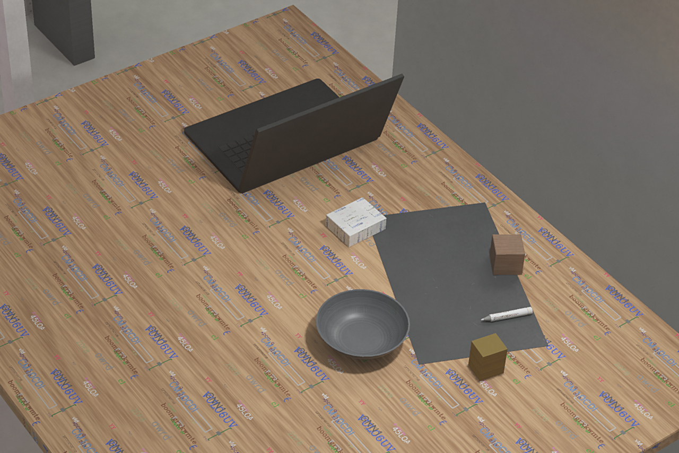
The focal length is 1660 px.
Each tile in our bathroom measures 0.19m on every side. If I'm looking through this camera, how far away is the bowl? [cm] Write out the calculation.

Actual span ≈ 16.2 cm
Edge pixels: (316, 324), (409, 324)
Apparent span = 409 - 316 = 93 px
Distance = focal length × actual span / apparent span = 1660 × 16.2 / 93 = 289.2 cm
